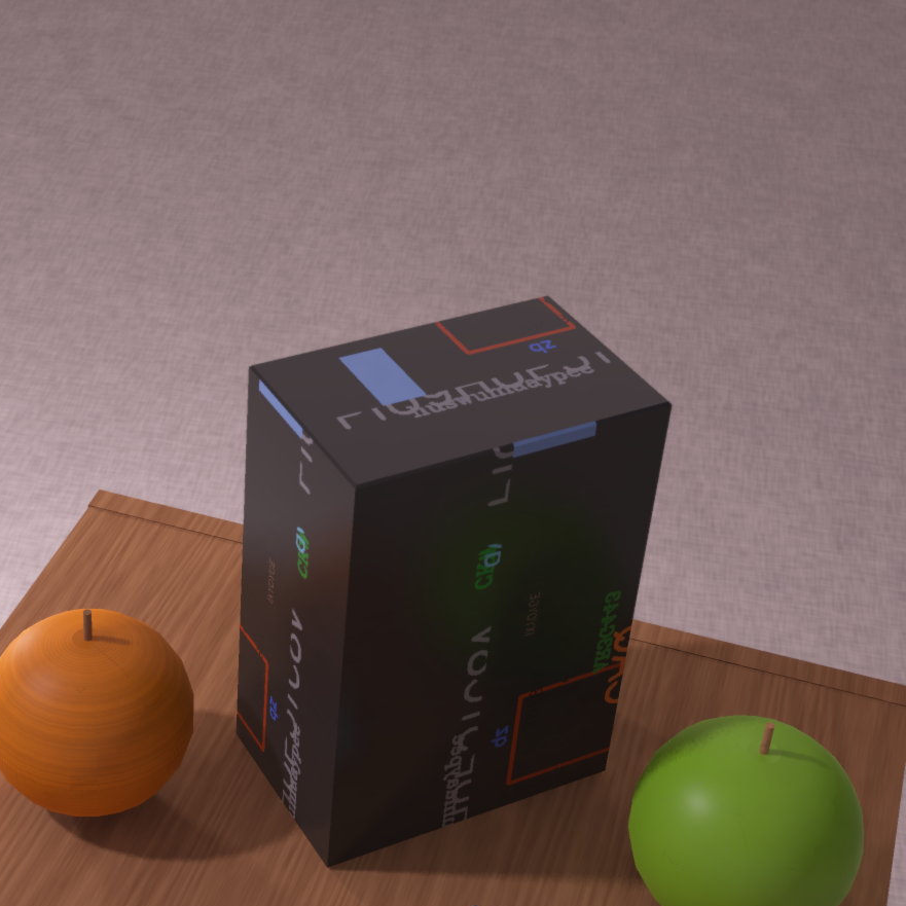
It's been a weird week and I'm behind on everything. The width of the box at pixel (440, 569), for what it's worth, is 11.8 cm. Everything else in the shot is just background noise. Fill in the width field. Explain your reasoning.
Actual size = 11.8 cm (your figure)
There's nothing to calculate: the width is 11.8 cm.
